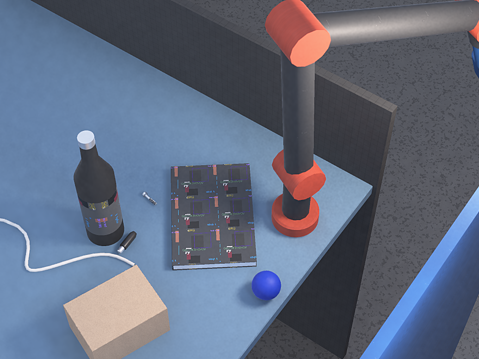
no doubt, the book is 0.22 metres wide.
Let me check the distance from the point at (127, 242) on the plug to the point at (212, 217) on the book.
0.24 metres
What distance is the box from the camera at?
2.24 metres
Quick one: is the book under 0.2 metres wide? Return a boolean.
false
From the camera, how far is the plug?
2.48 metres
